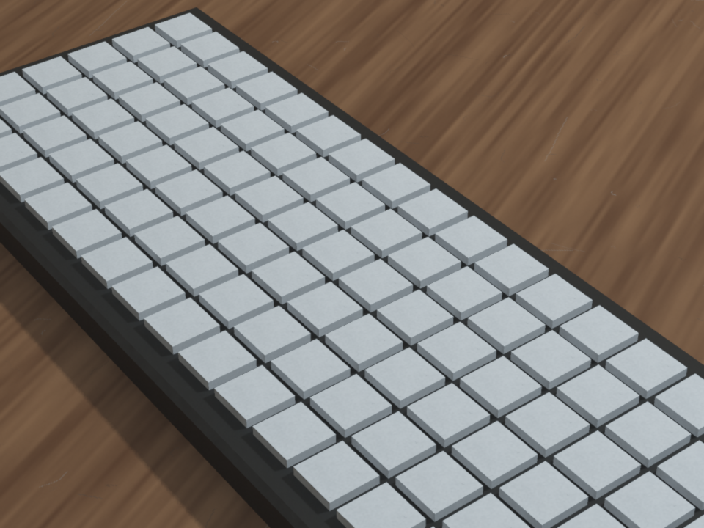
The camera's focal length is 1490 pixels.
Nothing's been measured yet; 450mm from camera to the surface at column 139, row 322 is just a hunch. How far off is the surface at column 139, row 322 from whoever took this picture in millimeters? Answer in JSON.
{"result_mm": 440}
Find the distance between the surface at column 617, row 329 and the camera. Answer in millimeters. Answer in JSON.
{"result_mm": 433}
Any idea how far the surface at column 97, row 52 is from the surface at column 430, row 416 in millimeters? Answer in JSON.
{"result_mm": 231}
